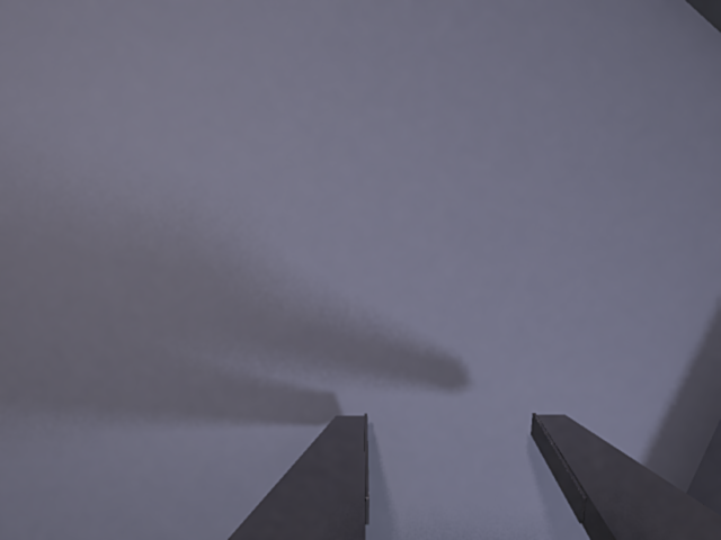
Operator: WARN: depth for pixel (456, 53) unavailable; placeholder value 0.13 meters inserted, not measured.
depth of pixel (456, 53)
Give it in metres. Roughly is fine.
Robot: About 0.14 meters from the camera.
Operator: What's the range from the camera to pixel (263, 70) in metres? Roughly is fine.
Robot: It's 0.13 meters away.
